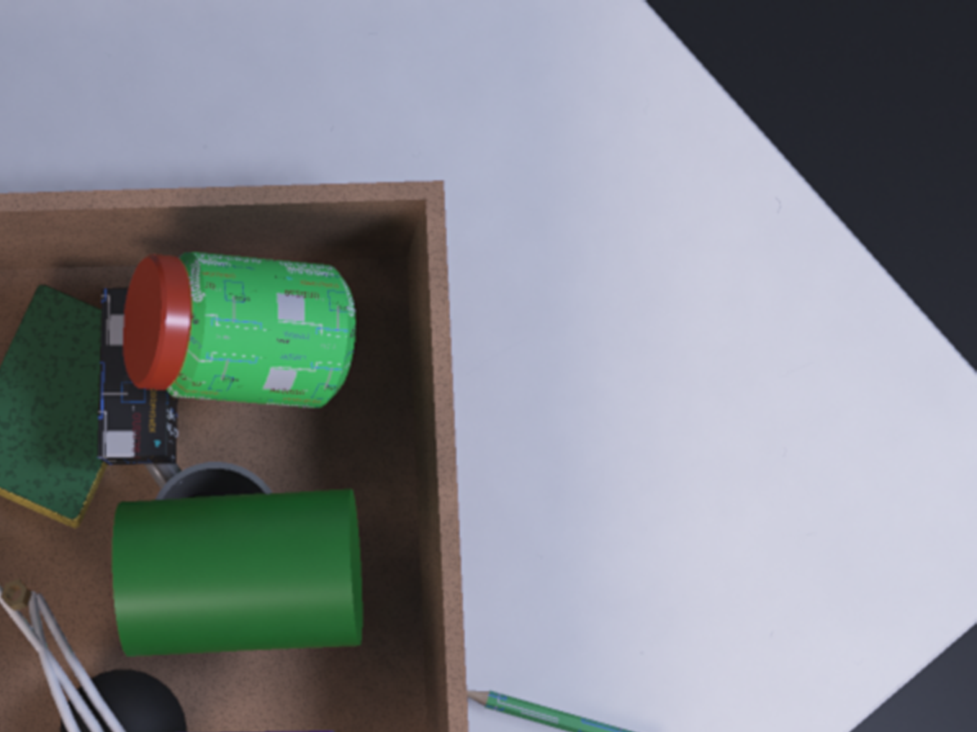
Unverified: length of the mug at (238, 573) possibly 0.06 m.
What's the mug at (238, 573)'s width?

~0.07 m

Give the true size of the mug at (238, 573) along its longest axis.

~0.11 m

